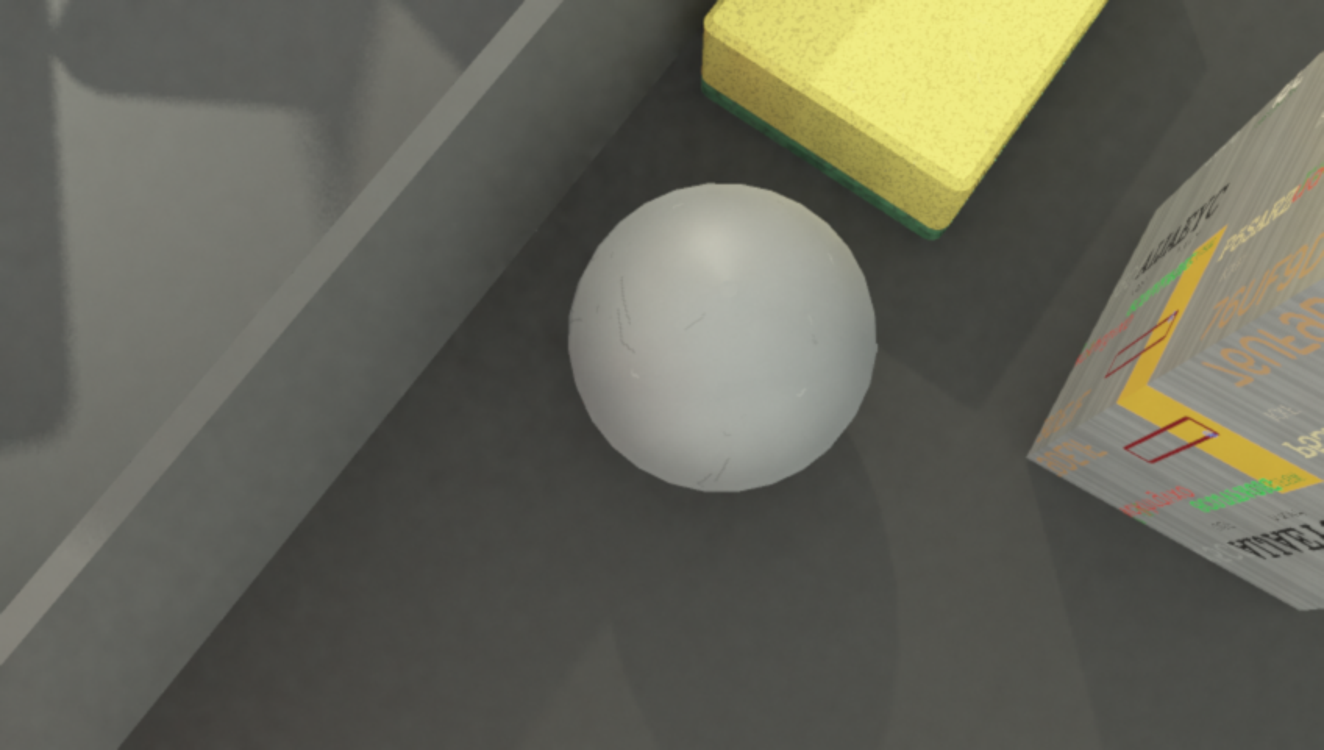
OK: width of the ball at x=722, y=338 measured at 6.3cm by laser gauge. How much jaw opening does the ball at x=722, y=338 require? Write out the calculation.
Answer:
True span ≈ 6.3 cm (from the question)
Answer: 6.3 cm
